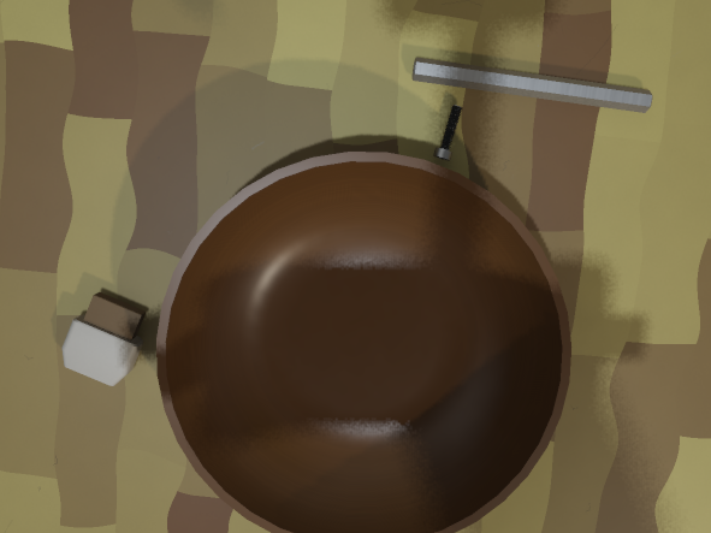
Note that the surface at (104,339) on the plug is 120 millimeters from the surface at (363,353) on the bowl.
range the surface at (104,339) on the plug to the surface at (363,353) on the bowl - 120 millimeters.
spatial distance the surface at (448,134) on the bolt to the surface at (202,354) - 148 millimeters.
